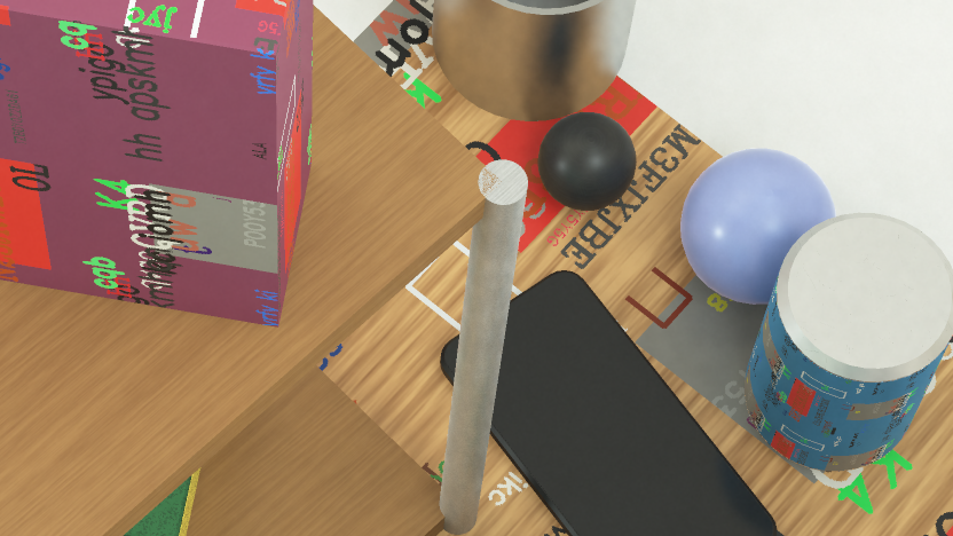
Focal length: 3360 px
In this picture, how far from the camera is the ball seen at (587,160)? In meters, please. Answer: Approx. 1.44 metres.
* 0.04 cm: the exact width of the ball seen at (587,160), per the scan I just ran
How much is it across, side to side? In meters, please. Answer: That 0.04 cm doesn't fit this picture. I'd estimate 0.04 metres.
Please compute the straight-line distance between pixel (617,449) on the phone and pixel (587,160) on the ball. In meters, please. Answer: Approx. 0.12 metres.
